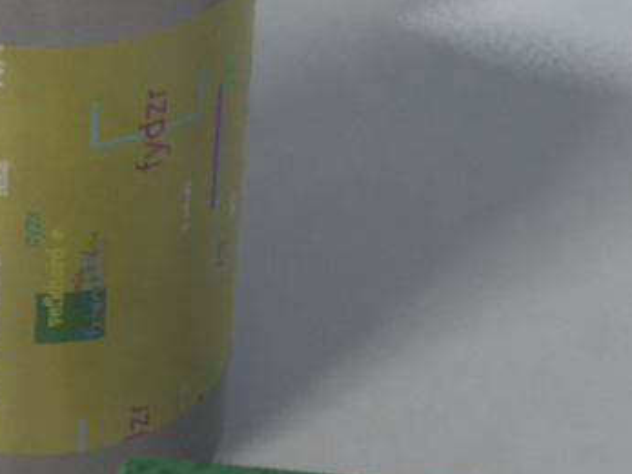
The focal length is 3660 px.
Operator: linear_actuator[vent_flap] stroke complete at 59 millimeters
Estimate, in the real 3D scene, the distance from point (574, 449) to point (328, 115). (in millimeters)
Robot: 90 millimeters
